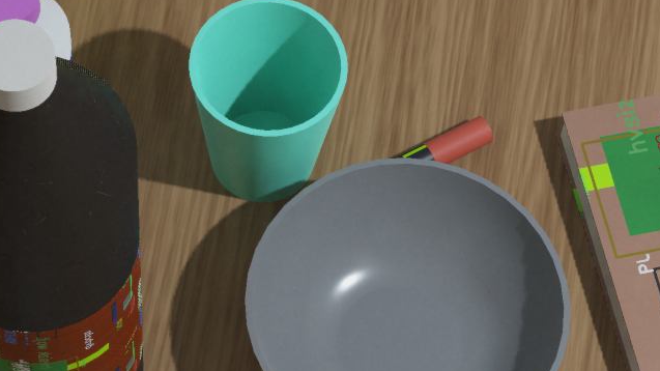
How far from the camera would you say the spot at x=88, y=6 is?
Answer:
133.3 centimeters.
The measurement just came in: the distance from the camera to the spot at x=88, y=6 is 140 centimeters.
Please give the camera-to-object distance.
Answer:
140 centimeters.
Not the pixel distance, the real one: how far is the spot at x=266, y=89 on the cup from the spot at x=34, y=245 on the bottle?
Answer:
31.2 centimeters.
